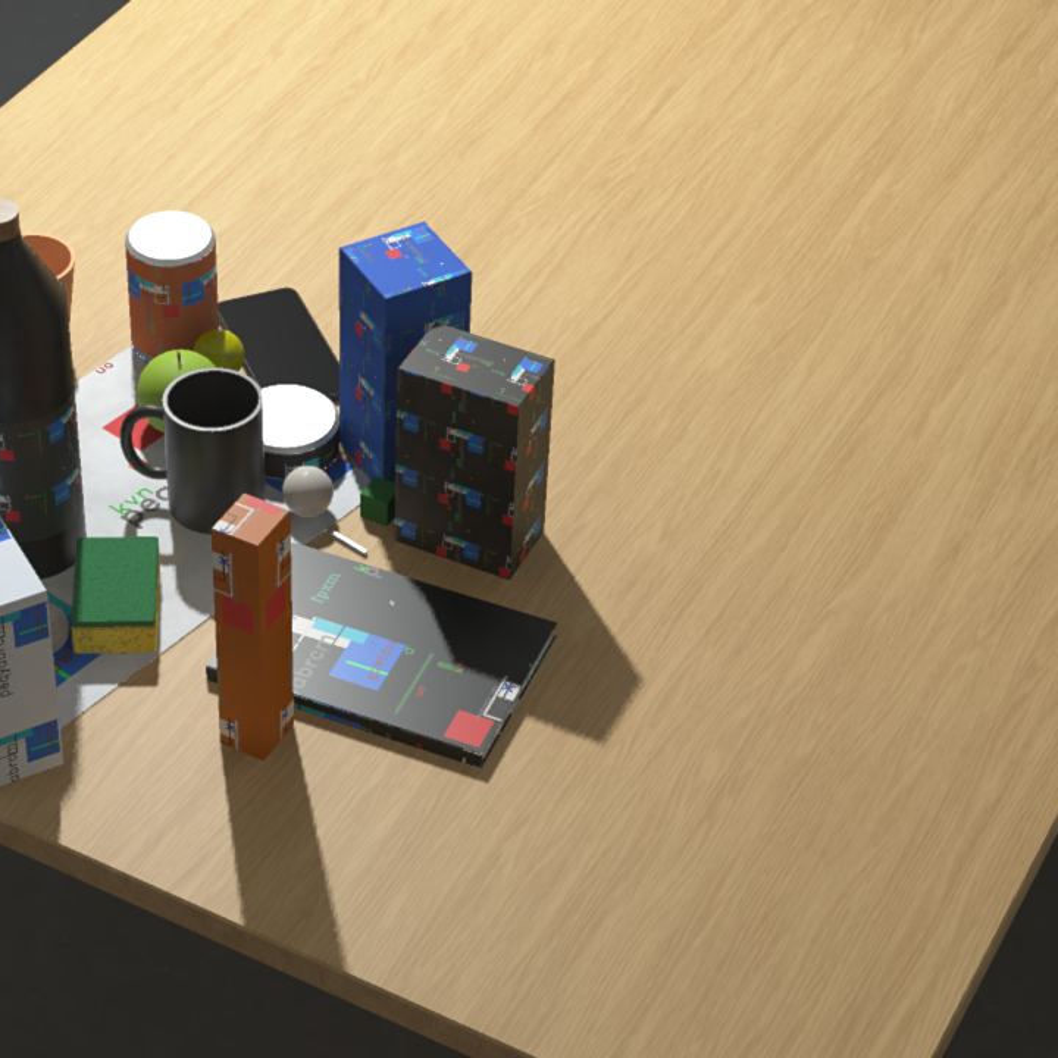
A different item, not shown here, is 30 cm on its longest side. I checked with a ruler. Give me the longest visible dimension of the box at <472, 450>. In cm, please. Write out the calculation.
Depth ≈ 210.4 cm
Edges: (463, 563), (478, 336)
Span in pixels = √((478 − 463)² + (563 − 336)²) = 227 px
Focal length ≈ 2800 px
Actual span = depth × span in pixels / focal length = 210.4 × 227 / 2800 = 17.1 cm
